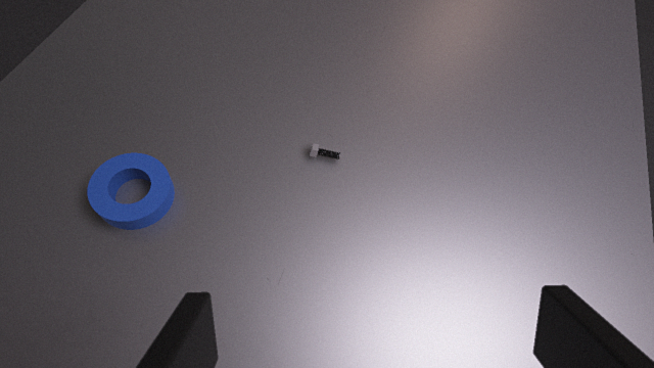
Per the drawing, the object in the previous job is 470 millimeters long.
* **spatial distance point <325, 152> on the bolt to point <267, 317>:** 154 millimeters
